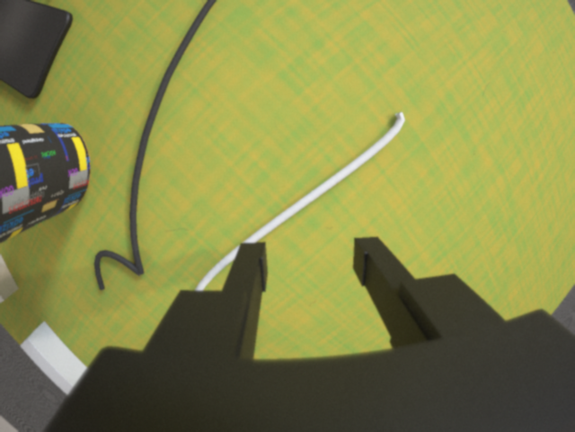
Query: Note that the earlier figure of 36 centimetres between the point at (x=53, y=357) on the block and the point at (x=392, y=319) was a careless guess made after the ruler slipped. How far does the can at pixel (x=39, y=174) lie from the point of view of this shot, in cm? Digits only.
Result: 10.4
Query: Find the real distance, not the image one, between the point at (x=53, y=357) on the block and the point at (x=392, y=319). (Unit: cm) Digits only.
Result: 31.5
